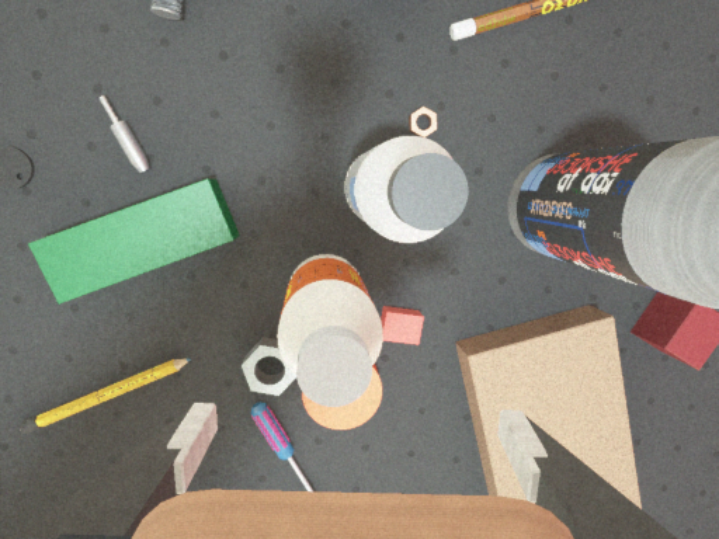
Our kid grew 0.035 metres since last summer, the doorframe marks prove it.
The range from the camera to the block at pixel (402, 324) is 0.319 metres.
